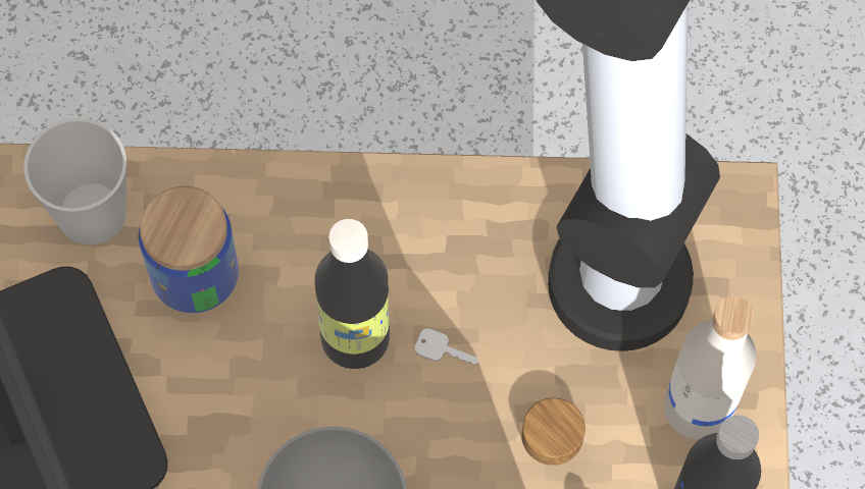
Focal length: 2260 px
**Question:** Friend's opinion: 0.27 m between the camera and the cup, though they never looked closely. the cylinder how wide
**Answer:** 0.05 m

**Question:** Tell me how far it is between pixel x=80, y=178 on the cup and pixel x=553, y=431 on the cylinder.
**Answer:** 0.48 m

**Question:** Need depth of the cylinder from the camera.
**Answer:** 1.91 m

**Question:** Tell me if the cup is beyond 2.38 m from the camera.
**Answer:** No

